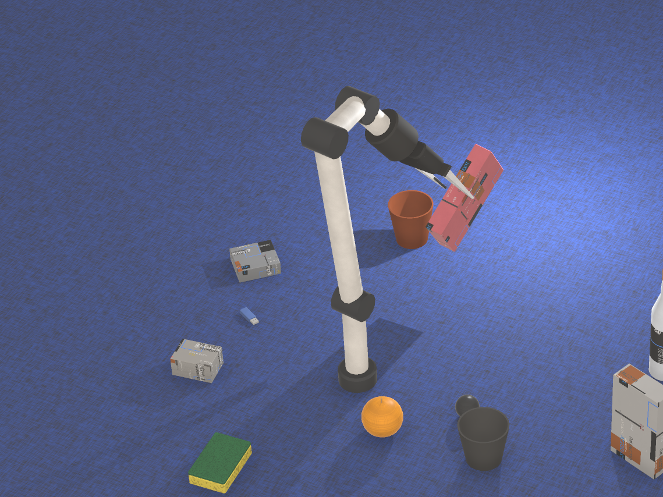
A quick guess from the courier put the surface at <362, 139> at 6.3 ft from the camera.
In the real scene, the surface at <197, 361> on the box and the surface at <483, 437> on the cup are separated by 1.8 ft, point to point.
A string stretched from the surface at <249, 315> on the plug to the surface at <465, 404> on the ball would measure 1.6 ft.
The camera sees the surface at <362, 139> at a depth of 15.2 ft.
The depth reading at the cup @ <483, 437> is 12.9 ft.
